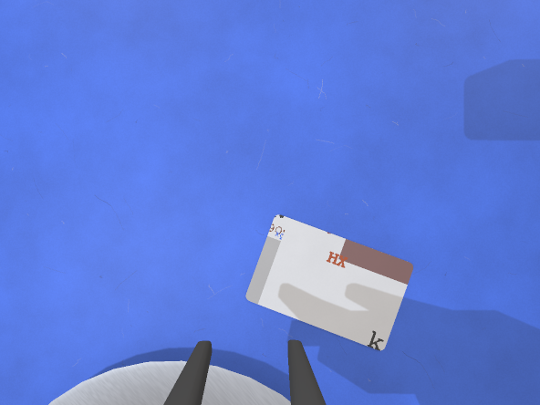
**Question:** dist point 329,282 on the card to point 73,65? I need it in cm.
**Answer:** 20 cm

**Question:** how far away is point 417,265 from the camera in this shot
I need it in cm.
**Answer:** 19 cm

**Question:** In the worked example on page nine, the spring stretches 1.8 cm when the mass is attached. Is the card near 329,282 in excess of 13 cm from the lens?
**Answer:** yes

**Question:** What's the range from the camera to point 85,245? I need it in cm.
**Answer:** 20 cm

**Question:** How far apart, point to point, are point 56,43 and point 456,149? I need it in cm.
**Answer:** 25 cm

